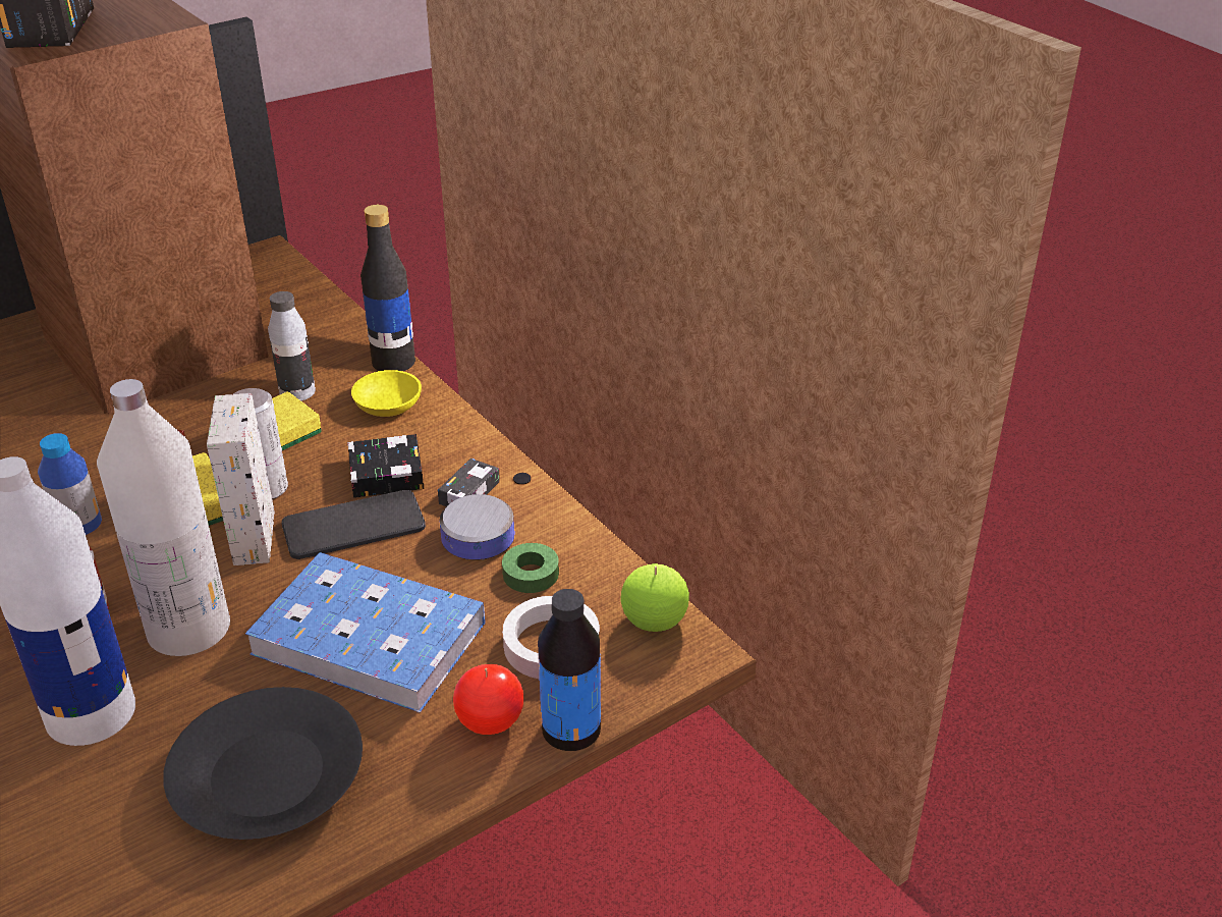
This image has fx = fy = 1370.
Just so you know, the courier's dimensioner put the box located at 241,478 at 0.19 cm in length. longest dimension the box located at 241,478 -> That 0.19 cm doesn't fit this picture. I'd estimate 0.19 metres.
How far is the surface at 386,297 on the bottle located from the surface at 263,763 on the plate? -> about 0.7 metres
